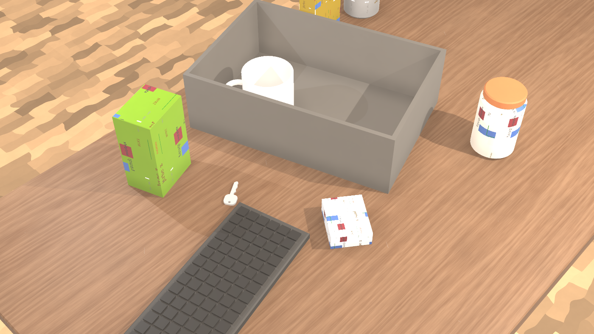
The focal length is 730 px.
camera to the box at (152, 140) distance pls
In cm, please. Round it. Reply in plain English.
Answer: About 110 cm from the camera.
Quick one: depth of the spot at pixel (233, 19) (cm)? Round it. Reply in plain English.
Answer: Maybe 296 cm.
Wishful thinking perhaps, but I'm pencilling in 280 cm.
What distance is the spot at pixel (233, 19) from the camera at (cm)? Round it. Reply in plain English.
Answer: The depth is 296 cm.
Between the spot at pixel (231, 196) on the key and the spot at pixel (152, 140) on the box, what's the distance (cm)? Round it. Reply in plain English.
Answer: ~17 cm
